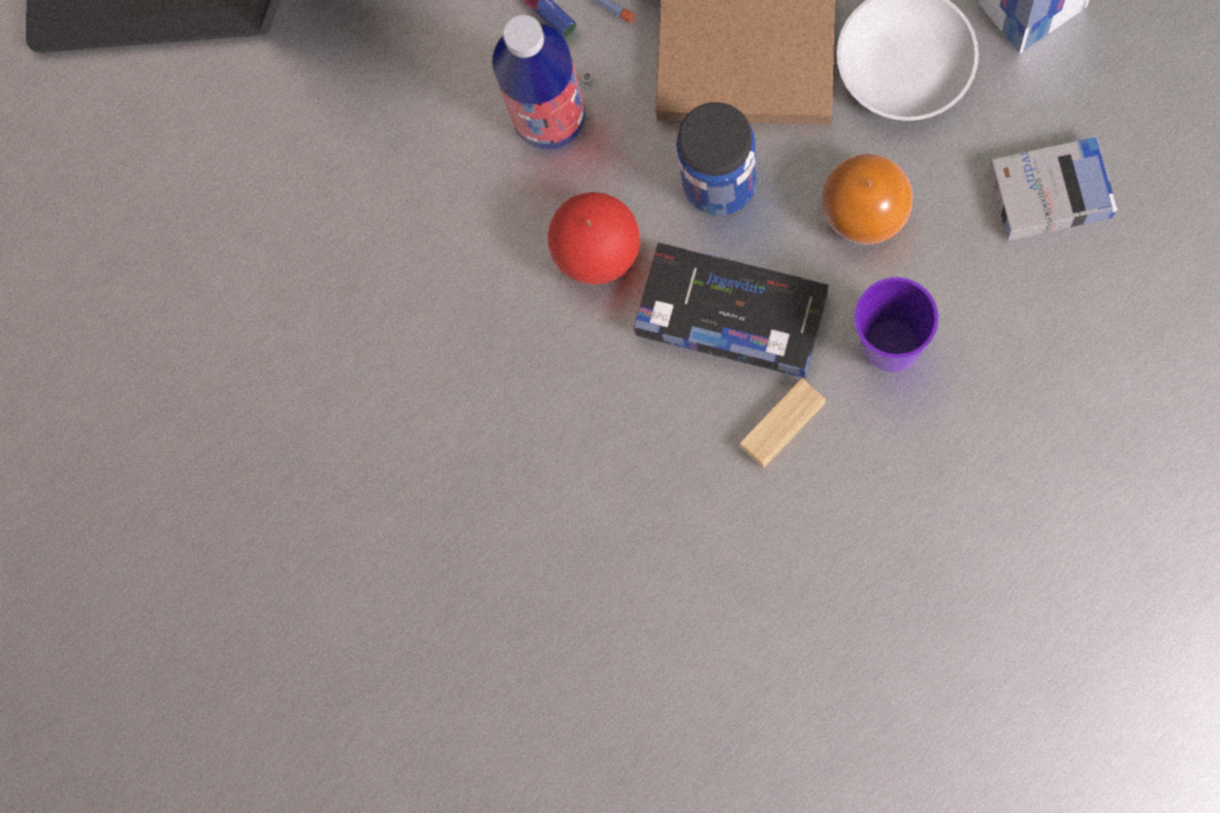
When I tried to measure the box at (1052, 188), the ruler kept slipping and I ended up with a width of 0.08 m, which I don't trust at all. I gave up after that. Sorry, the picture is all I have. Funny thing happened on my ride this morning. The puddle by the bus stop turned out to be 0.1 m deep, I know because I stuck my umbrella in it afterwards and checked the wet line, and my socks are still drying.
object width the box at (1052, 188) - 0.1 m
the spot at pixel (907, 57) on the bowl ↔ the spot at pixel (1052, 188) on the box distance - 0.18 m
